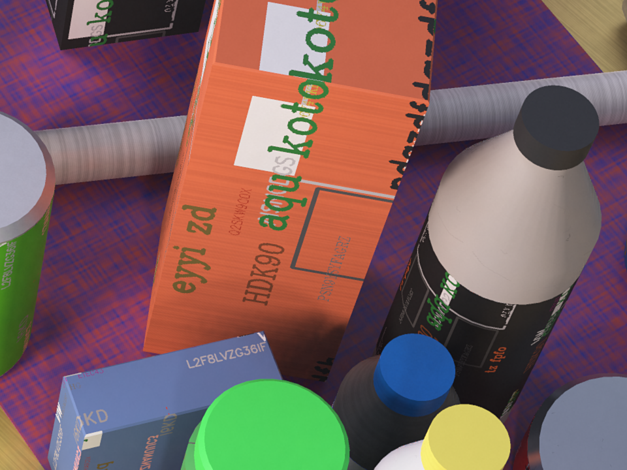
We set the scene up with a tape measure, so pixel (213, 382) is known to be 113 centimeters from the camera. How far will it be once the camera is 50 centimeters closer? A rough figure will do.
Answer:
63 centimeters.
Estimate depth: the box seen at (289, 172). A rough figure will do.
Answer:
About 109 centimeters.
